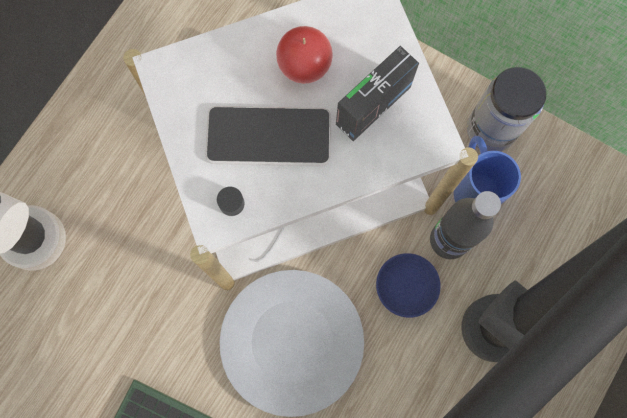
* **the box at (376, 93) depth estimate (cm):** 74.3
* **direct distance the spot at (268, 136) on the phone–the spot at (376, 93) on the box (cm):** 13.5
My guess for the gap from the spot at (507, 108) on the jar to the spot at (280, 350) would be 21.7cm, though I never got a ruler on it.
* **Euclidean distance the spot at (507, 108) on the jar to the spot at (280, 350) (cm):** 45.9
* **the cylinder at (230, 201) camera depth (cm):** 76.6
